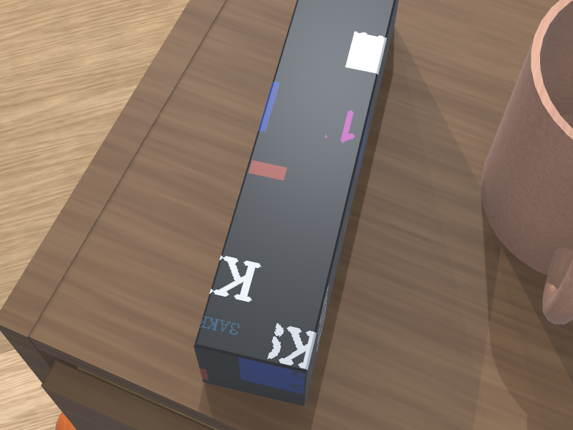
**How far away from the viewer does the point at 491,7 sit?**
43.3 centimetres

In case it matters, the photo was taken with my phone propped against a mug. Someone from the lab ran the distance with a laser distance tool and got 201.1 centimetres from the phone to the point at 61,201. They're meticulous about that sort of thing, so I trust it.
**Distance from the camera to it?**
201.1 centimetres

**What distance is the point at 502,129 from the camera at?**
35.4 centimetres

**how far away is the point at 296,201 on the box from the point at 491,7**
15.9 centimetres

